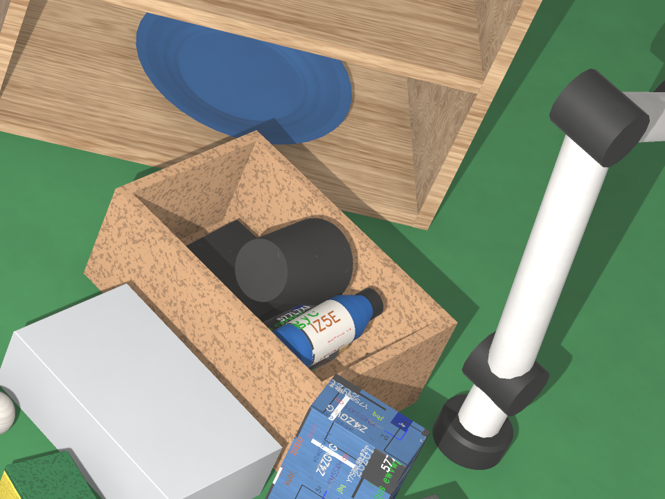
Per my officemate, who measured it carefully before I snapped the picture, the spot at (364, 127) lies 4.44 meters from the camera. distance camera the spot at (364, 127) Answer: 4.44 meters
